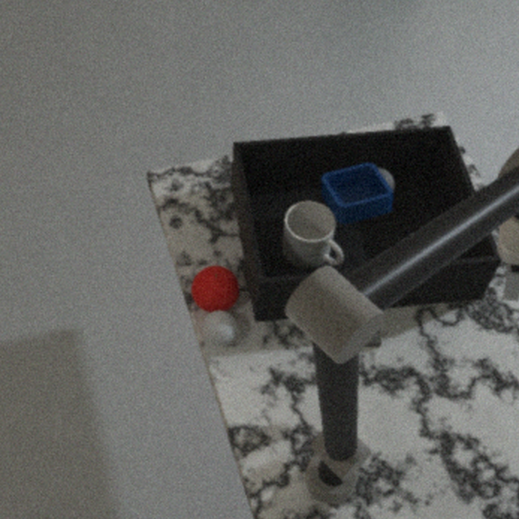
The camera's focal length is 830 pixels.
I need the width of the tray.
0.11 metres
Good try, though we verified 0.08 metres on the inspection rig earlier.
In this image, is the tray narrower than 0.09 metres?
Yes
